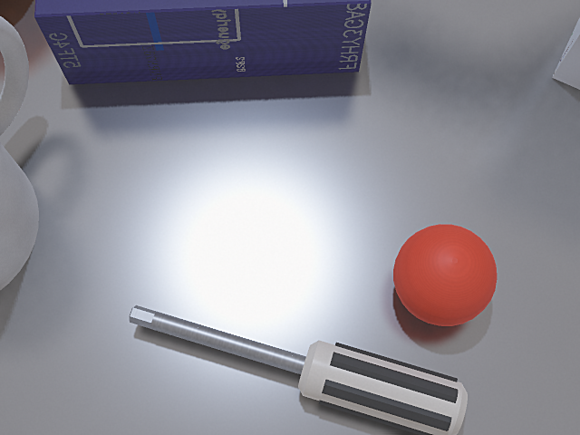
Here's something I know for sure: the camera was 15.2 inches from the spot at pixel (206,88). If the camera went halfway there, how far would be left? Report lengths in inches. Going by the figure you gave, it's 7.6 inches.
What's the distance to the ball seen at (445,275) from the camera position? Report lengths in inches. 12.3 inches from the camera.
